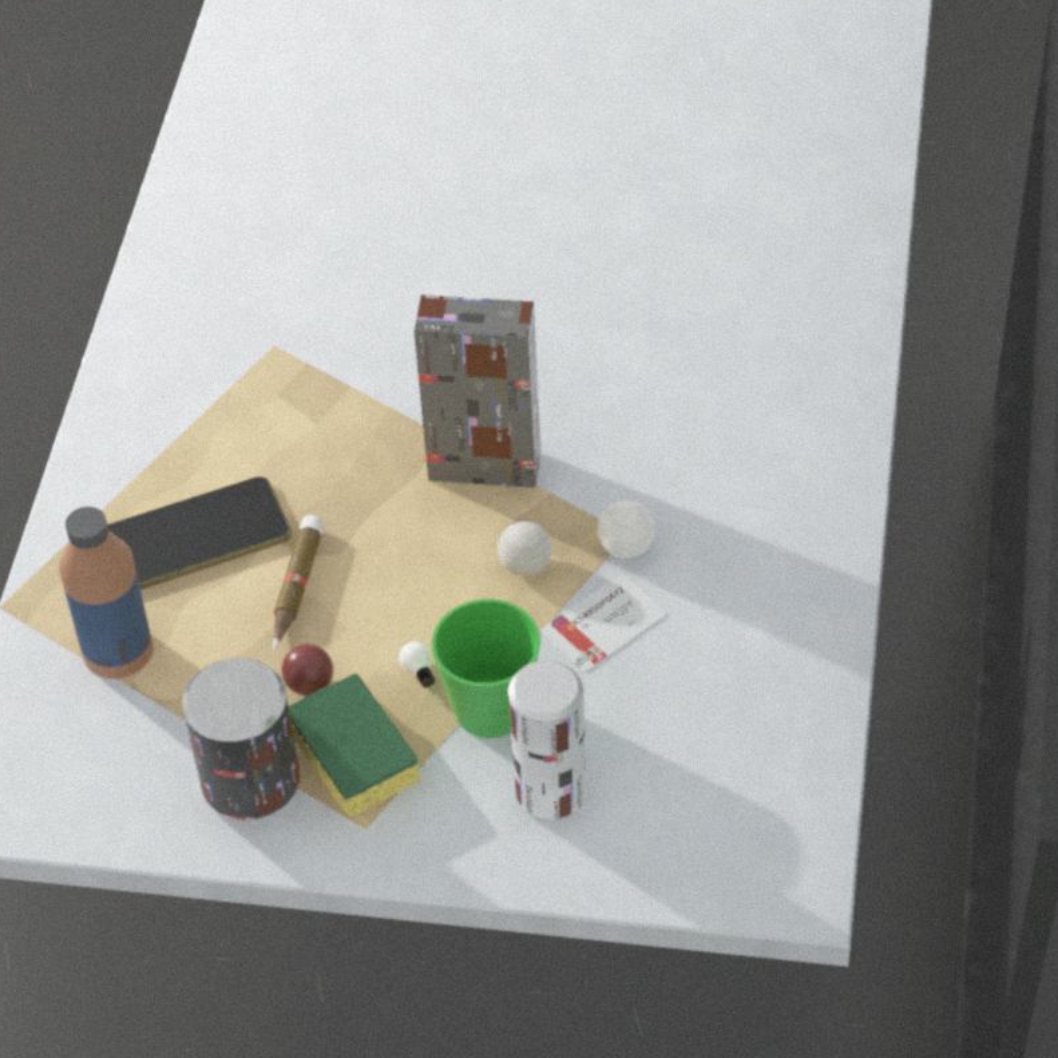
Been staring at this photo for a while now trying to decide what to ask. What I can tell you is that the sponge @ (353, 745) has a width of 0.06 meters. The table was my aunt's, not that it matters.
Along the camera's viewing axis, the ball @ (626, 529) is 1.97 meters out.
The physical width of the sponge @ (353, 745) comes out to 0.06 meters.
